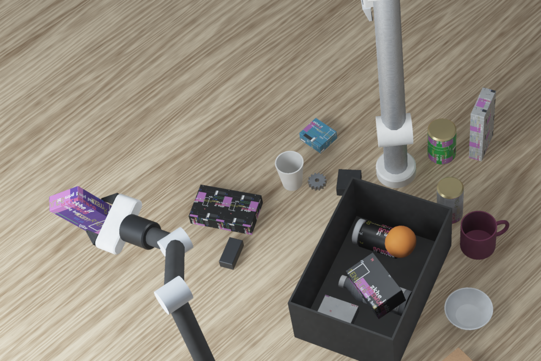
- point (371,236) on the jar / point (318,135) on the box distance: 0.38 meters
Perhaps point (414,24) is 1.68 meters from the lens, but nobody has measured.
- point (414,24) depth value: 3.42 meters
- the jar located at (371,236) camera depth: 2.95 meters
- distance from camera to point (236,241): 3.04 meters
